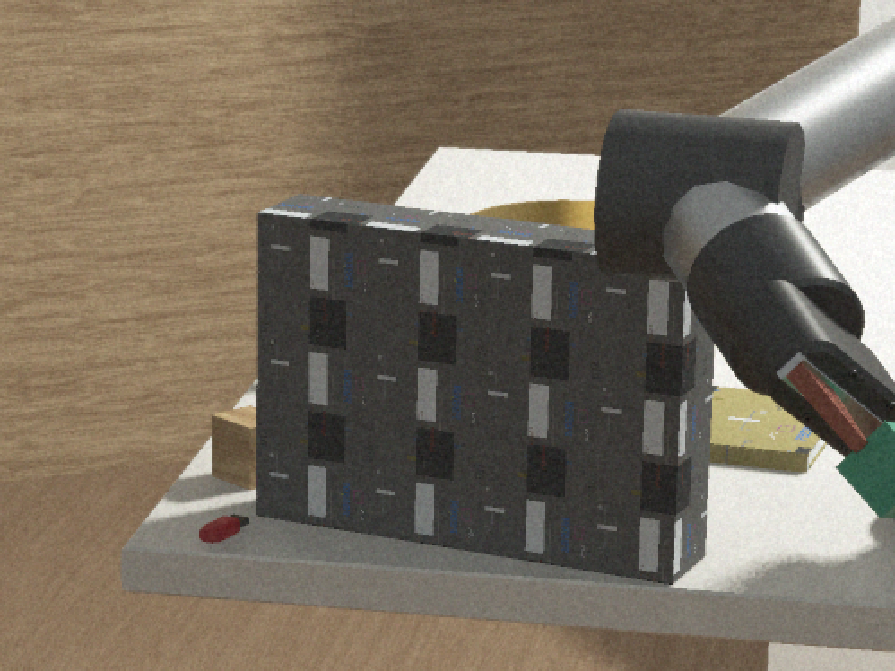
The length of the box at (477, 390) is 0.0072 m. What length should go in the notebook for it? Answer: It looks closer to 0.29 m, so I'd double-check that 0.0072 m.
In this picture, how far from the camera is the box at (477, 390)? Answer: That's 2.09 m.
